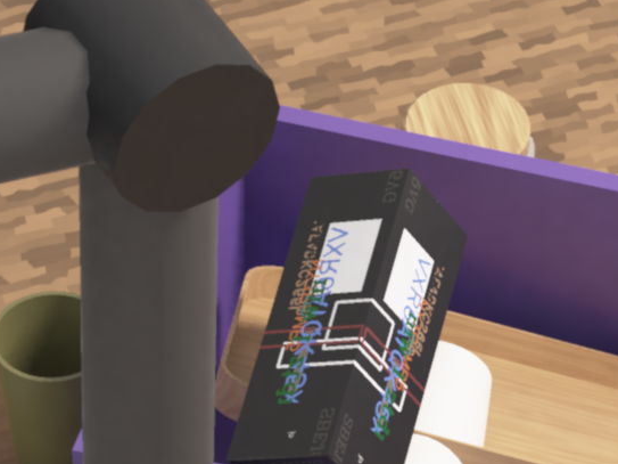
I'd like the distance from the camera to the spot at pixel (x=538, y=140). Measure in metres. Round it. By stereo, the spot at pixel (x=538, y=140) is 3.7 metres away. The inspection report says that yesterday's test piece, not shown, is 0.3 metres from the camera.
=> 3.7
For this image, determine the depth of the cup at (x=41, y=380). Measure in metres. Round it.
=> 2.5
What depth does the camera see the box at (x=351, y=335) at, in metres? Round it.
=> 2.4
